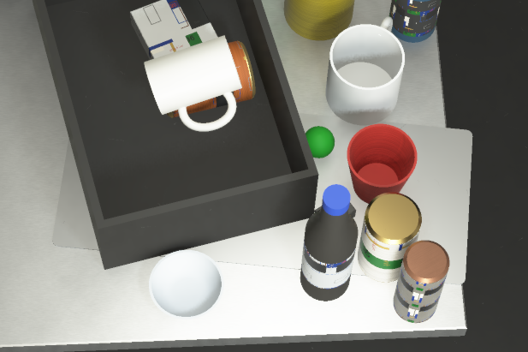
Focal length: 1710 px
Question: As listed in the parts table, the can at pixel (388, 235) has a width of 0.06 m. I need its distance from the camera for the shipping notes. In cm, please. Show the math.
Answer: Physical size: about 6.0 cm (your figure)
Edges: (361, 231), (414, 242)
Size in pixels = sqrt((414 - 361)^2 + (242 - 231)^2) = 54 px
Distance from the camera = focal length * physical size / size in pixels = 1710 * 6.0 / 54 = 190.0 cm
